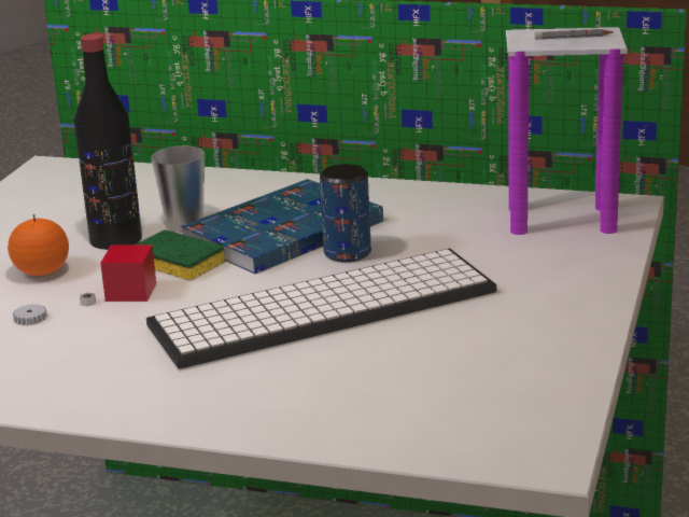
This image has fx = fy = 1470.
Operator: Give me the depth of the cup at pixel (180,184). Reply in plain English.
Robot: The cup at pixel (180,184) sits 2.1 m from the camera.
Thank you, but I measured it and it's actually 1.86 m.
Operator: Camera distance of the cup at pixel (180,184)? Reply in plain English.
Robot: Relative to the camera, the cup at pixel (180,184) sits at a depth of 1.86 m.
